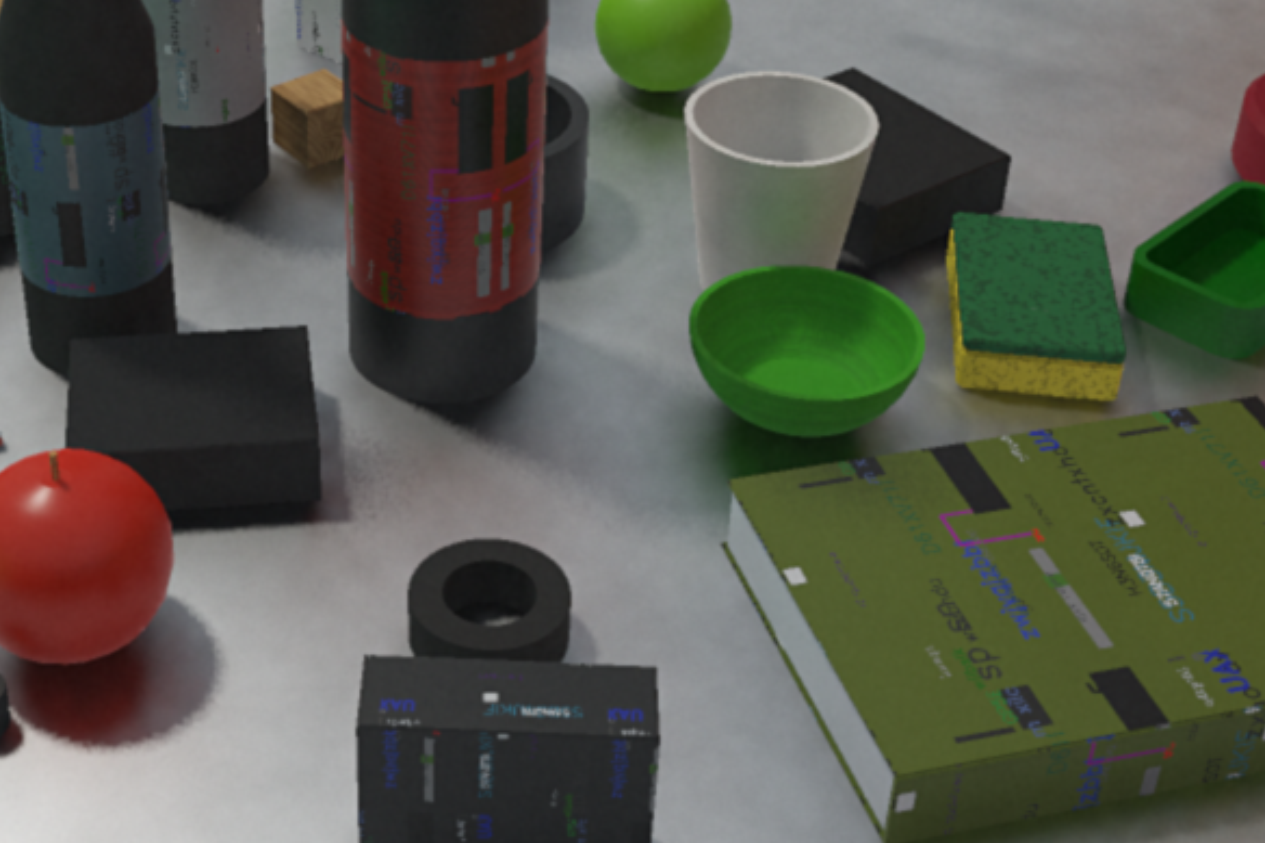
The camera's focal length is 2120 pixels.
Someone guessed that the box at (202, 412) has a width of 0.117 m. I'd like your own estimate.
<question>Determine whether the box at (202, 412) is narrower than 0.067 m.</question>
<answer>No.</answer>
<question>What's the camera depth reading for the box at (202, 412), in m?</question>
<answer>0.775 m.</answer>
